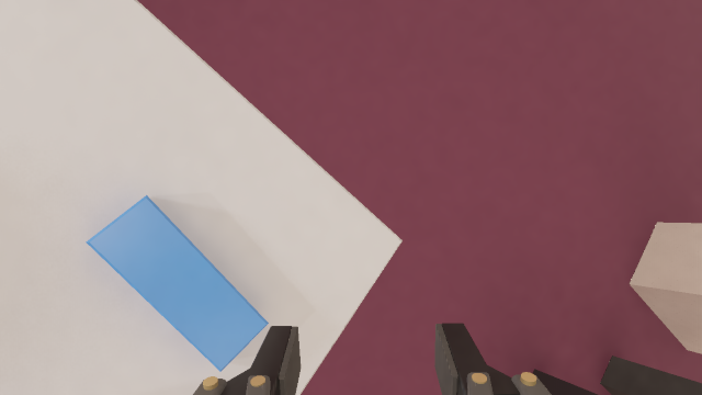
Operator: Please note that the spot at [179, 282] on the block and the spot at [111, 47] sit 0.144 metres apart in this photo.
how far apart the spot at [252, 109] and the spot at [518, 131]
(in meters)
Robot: 1.529 metres.
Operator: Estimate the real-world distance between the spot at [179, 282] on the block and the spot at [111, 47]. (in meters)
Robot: 0.144 metres.
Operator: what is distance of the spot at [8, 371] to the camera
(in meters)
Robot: 0.228 metres.
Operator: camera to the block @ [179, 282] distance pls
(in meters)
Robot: 0.245 metres.
